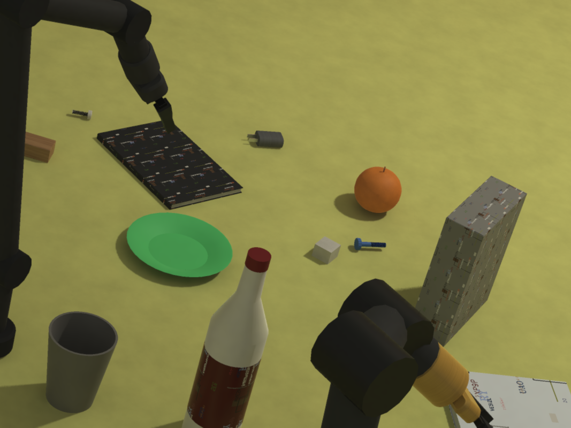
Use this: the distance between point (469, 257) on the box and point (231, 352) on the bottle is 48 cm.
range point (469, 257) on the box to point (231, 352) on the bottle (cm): 48
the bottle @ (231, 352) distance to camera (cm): 222
